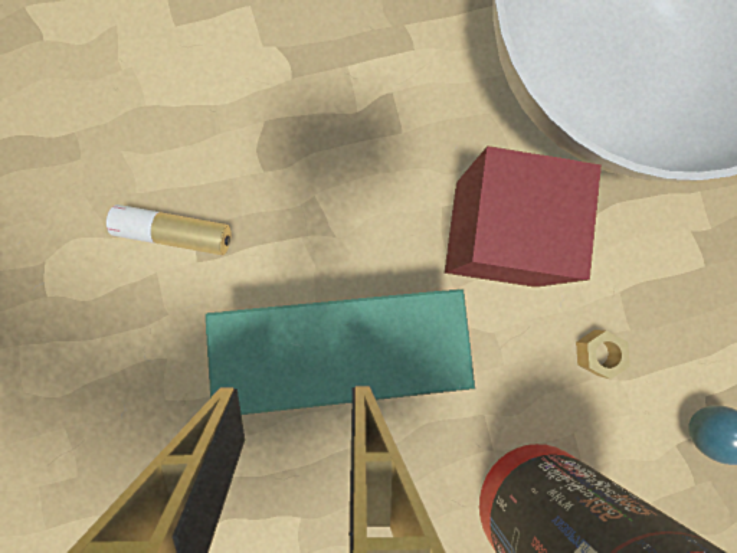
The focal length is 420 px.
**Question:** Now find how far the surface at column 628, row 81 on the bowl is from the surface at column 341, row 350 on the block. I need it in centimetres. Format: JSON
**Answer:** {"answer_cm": 19.8}

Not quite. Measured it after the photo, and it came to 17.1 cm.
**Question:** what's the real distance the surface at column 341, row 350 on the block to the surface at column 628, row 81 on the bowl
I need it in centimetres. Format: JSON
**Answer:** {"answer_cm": 17.1}

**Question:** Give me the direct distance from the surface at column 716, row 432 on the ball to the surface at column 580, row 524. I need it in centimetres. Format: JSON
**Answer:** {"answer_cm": 8.6}

